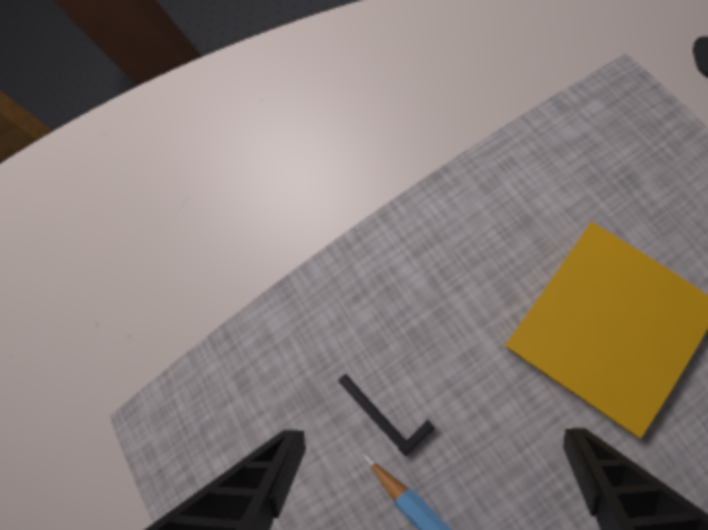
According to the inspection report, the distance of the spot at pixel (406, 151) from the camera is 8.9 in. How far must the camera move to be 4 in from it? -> Going by the figure you gave, it's 4.9 in.
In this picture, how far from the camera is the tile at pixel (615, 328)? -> The depth is 6.6 in.
